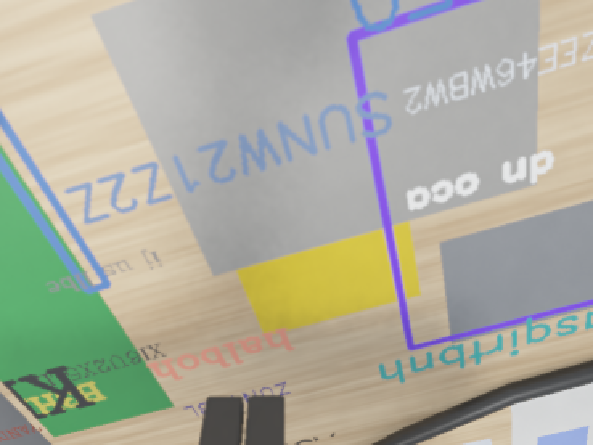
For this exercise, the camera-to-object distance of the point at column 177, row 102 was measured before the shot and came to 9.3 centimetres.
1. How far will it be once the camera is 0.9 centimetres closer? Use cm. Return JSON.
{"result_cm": 8.4}
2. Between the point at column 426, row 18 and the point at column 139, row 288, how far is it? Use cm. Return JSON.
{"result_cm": 8.7}
